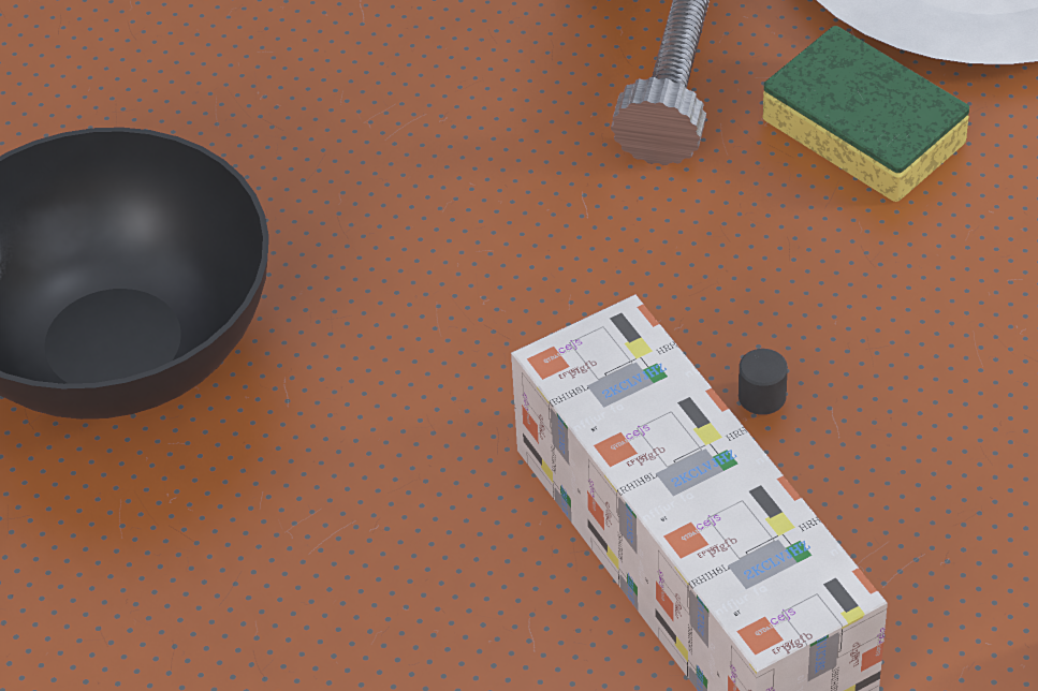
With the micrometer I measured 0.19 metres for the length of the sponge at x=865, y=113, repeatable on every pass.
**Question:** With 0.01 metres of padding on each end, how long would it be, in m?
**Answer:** 0.21 metres

